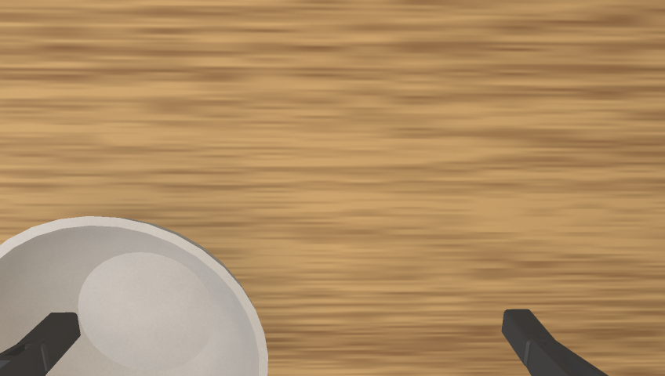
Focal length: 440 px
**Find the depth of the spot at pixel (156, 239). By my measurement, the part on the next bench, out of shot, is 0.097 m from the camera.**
Approximately 0.155 m

